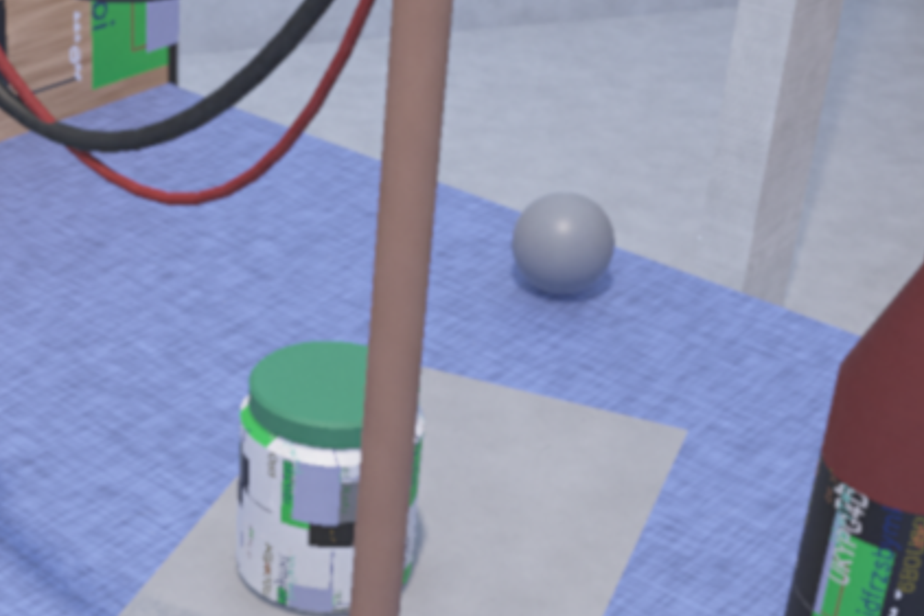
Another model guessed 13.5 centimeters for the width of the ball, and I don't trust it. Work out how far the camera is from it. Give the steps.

Physical size ≈ 6.4 cm
Edge pixels: (513, 242), (614, 242)
Apparent size = 614 - 513 = 101 px
Focal length ≈ 1790 px
Distance from the camera = focal length · physical size / apparent size = 1790 · 6.4 / 101 = 113.4 cm
